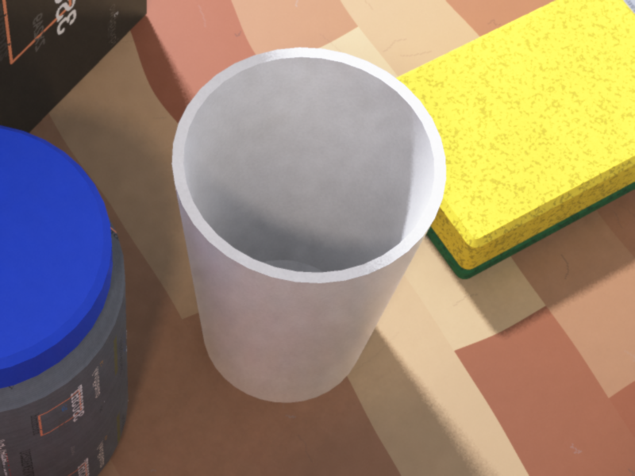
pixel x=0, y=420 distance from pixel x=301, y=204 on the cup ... 0.131 meters.
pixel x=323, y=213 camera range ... 0.527 meters.
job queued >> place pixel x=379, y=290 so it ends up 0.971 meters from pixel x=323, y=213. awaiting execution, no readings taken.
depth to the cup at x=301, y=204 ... 0.526 meters.
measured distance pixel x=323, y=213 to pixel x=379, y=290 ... 0.071 meters.
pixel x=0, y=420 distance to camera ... 0.435 meters.
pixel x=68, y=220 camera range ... 0.435 meters.
